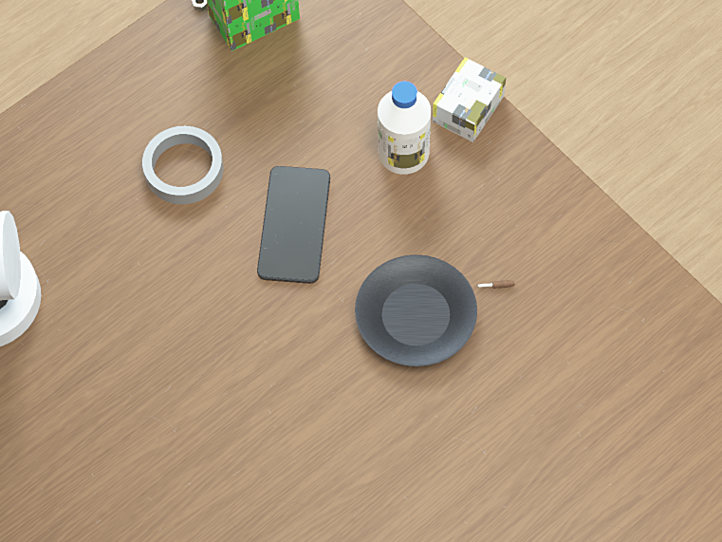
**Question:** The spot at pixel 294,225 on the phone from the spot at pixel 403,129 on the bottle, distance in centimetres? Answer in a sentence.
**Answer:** The 3D distance between the spot at pixel 294,225 on the phone and the spot at pixel 403,129 on the bottle comes to 18 cm.

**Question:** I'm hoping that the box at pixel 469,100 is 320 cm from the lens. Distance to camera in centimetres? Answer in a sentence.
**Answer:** The range from the camera to the box at pixel 469,100 is 202 cm.

